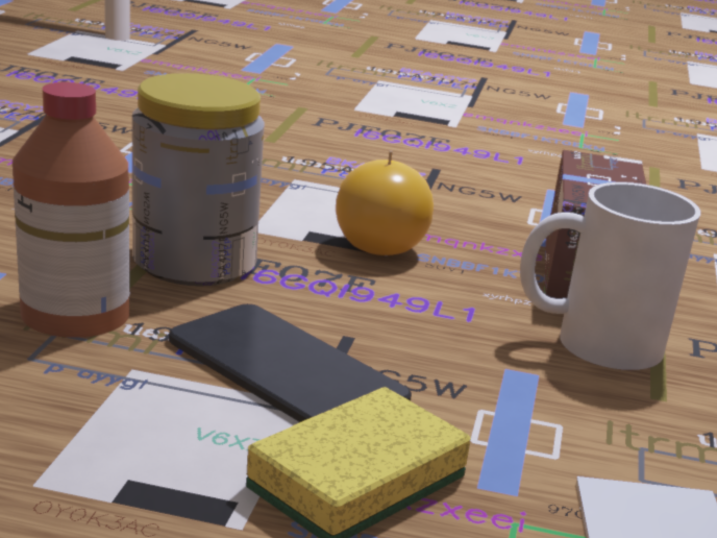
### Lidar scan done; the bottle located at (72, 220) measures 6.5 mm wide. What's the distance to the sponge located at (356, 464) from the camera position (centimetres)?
57.5 cm

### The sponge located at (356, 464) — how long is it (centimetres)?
10.8 cm

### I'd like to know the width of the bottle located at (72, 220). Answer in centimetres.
Roughly 6.5 cm. The 6.5 mm figure must have the wrong number or unit.

